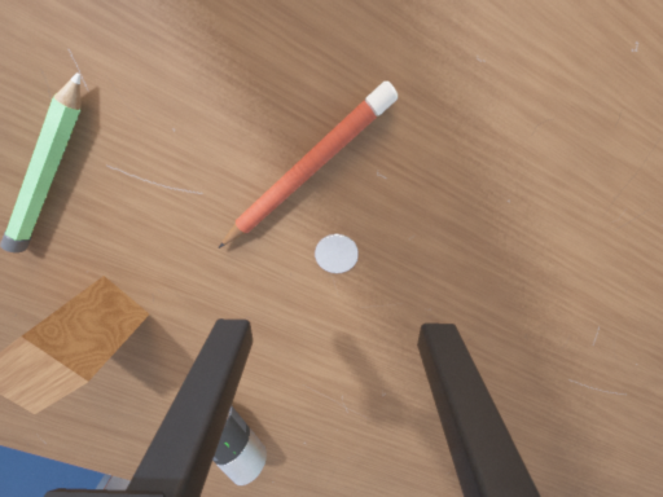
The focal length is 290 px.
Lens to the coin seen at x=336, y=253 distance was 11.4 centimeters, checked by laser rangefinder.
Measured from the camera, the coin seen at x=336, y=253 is 11.4 centimeters away.
